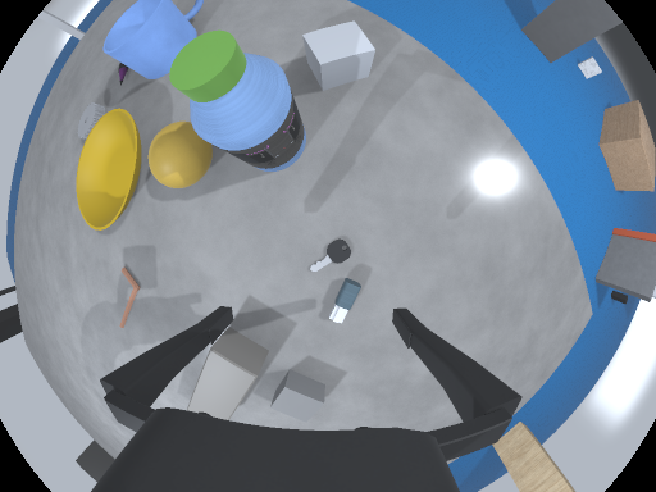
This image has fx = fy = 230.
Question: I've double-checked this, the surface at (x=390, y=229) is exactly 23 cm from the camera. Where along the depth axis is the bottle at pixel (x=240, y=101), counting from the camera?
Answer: 9.8 cm

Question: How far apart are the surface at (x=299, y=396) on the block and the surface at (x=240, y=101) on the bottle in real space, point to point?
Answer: 27.9 cm

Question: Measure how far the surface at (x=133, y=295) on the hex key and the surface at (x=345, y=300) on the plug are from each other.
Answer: 29.7 cm

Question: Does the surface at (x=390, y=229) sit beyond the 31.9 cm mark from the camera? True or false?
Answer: False

